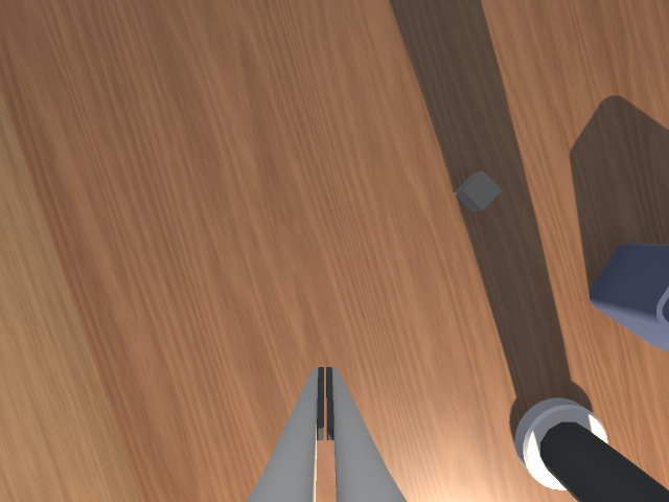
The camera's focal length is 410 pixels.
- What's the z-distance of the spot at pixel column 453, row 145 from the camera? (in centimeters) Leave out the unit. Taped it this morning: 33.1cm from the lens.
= 33.1
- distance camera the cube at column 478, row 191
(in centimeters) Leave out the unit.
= 31.2
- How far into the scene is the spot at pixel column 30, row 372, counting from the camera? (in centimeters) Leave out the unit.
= 25.8
